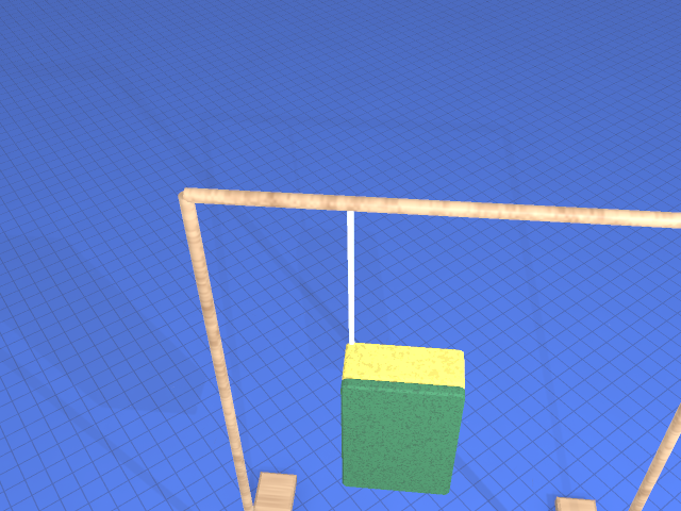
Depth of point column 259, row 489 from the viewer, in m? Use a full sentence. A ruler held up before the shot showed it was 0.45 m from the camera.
The scene depth at point column 259, row 489 is 0.45 m.
